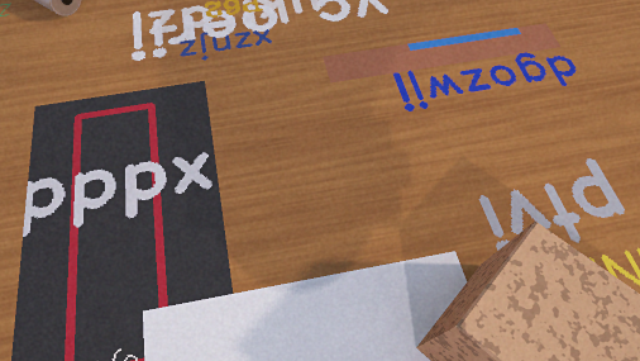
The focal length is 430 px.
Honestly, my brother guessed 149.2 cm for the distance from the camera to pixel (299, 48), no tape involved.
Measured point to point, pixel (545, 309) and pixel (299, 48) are 18.1 cm apart.
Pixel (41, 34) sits 24.5 cm from the camera.
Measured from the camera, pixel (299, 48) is 24.9 cm away.
